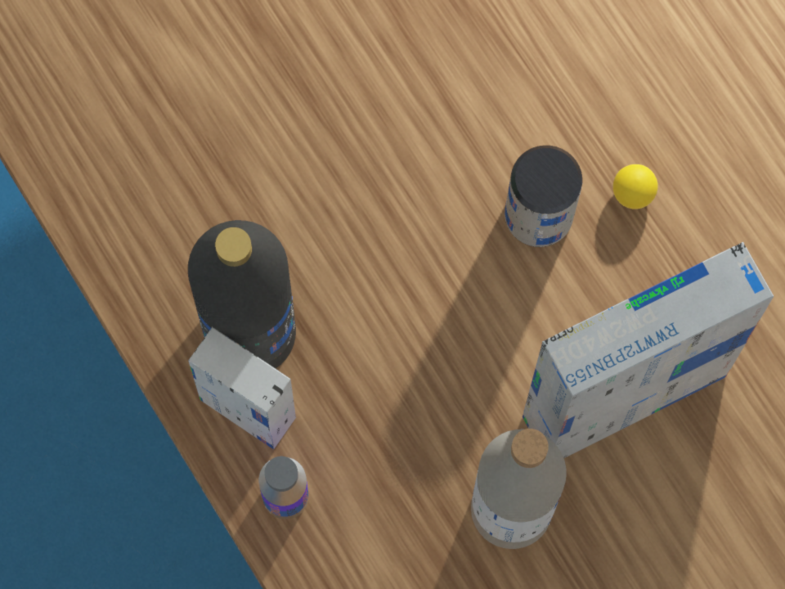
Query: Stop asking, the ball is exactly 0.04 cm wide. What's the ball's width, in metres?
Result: Roughly 0.04 metres. The 0.04 cm figure must have the wrong number or unit.
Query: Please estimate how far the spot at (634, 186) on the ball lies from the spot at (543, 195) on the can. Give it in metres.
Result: 0.13 metres
